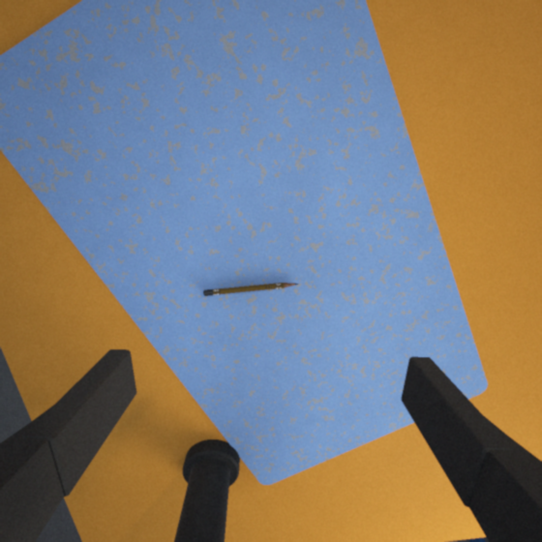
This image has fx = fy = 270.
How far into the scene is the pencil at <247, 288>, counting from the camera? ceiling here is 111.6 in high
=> Around 13.6 in.
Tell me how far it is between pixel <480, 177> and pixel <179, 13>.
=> Around 15.1 in.
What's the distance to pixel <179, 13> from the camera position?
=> Around 10.4 in.
